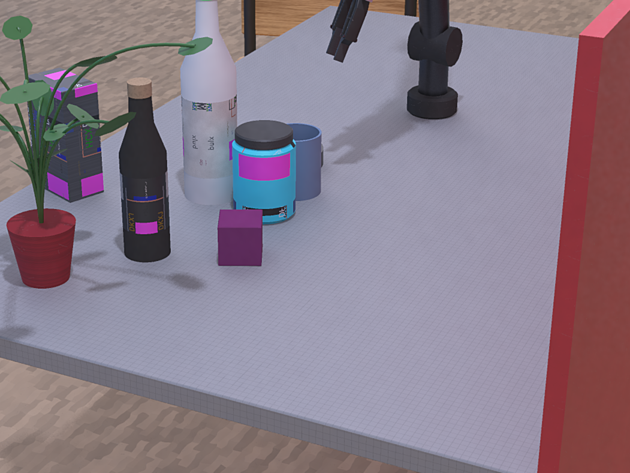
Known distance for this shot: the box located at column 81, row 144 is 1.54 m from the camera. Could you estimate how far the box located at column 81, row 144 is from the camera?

1.54 m

